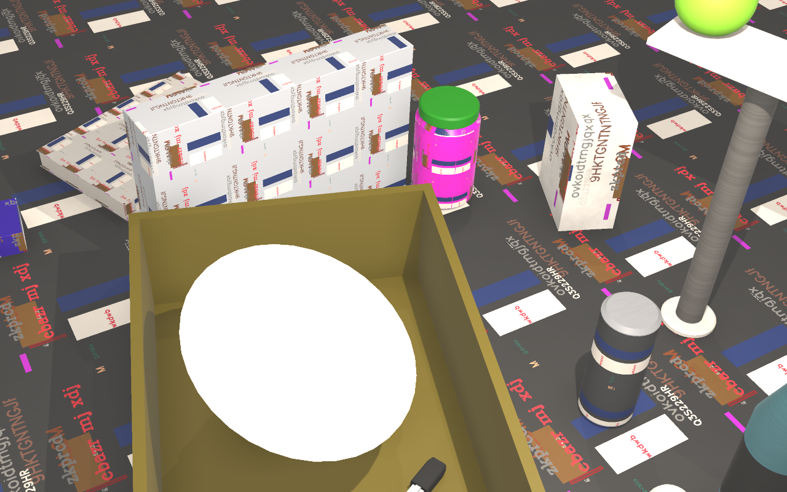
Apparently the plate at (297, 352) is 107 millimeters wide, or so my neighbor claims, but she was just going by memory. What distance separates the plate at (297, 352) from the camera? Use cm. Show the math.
Physical size ≈ 20.8 cm
Edges: (189, 291), (405, 414)
Size in the image = sqrt((405 - 189)^2 + (414 - 291)^2) = 249 px
Focal length ≈ 1000 px
Distance = focal length * physical size / size in the image = 1000 * 20.8 / 249 = 83.5 cm
